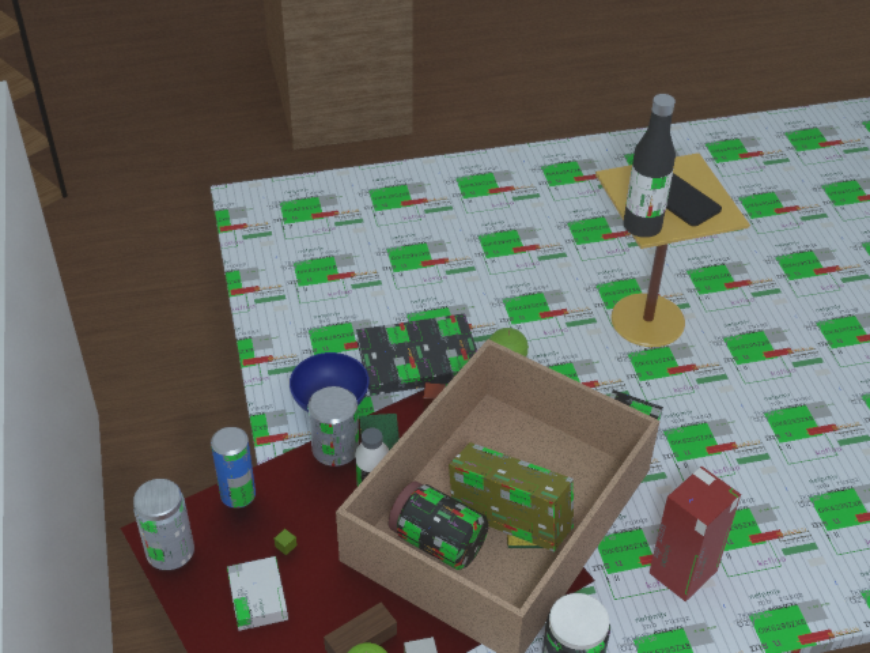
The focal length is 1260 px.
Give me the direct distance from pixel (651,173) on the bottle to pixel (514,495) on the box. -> Roughly 0.51 metres.
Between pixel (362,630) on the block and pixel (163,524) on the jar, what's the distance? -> Roughly 0.31 metres.
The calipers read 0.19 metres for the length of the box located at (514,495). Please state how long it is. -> 0.19 metres.
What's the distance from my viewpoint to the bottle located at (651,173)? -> Roughly 1.84 metres.
